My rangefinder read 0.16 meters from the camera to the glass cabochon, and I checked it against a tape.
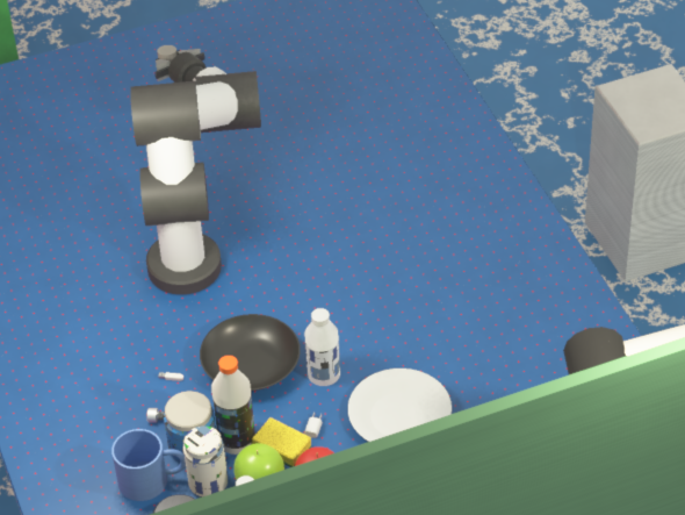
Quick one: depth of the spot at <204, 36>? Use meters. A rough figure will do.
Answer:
Somewhere near 4.1 meters.
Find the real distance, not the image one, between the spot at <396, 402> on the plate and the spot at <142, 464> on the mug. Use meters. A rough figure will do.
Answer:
Estimated: 0.4 meters.
